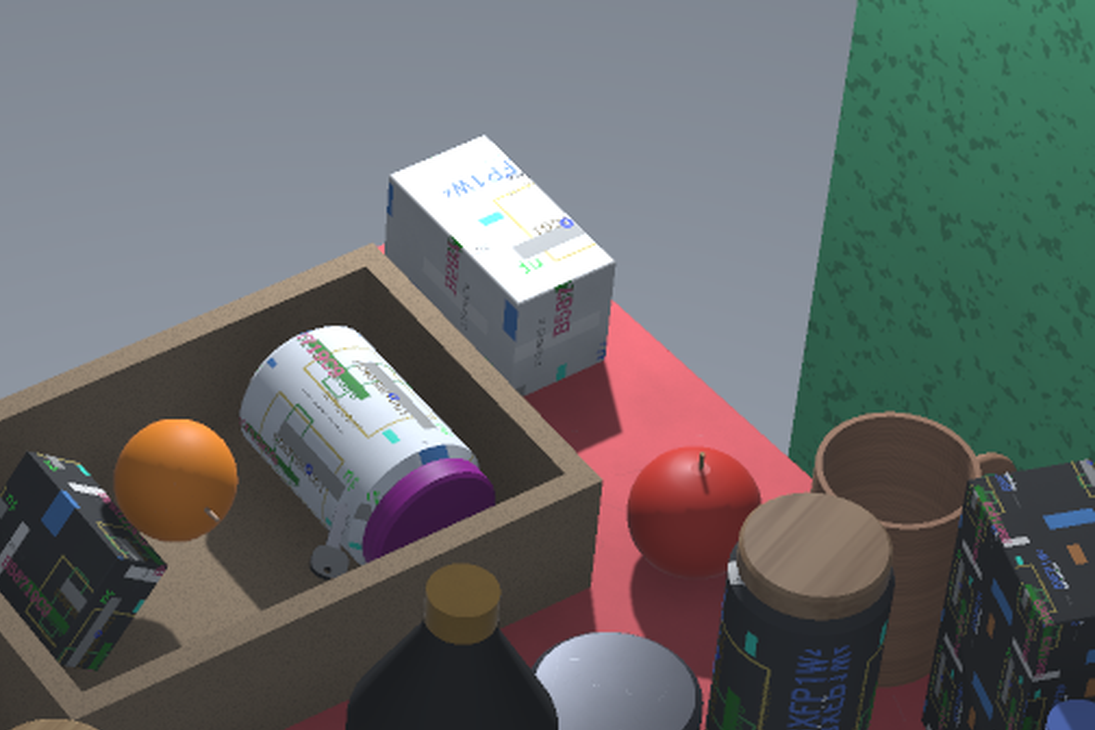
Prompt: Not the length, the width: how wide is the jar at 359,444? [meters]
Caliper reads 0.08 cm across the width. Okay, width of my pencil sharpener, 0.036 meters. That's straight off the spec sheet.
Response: Roughly 0.08 meters. The 0.08 cm figure must have the wrong number or unit.

